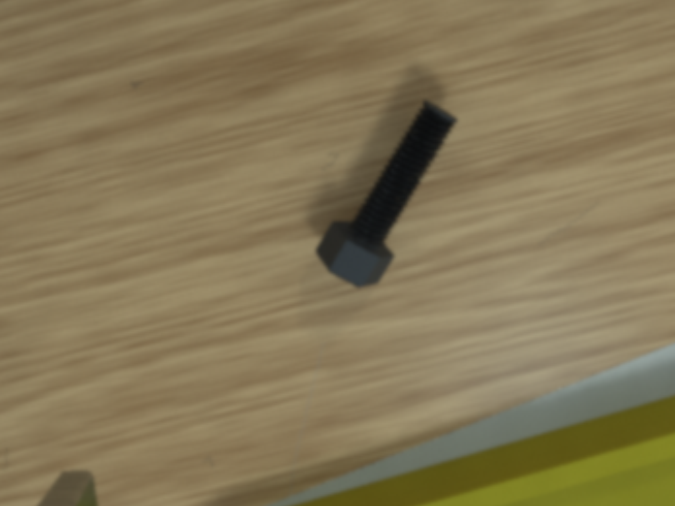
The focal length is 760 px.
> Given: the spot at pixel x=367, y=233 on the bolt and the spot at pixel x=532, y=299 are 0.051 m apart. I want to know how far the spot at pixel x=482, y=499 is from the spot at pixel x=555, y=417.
0.031 m
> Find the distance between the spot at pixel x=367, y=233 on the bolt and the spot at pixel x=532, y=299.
0.051 m
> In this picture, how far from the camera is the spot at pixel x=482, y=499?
0.203 m
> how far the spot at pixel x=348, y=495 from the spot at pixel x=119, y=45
0.136 m
